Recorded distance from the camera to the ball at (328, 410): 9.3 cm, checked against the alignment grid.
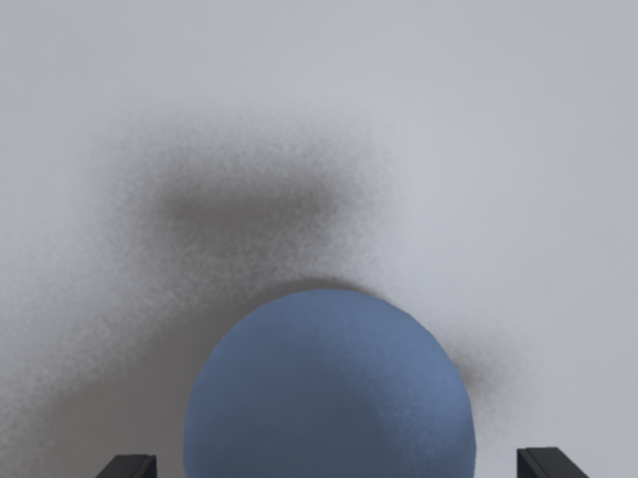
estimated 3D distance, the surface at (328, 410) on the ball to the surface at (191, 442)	3.2 cm
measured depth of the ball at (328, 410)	9.3 cm
